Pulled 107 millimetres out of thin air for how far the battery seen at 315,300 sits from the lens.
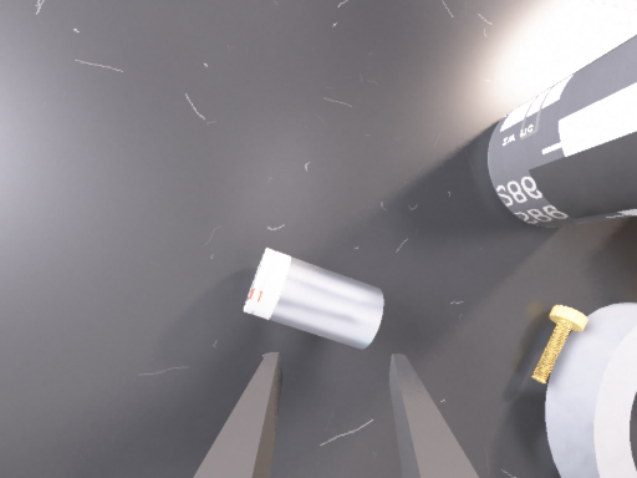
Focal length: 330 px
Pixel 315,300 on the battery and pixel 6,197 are 125 millimetres apart.
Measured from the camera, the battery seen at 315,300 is 122 millimetres away.
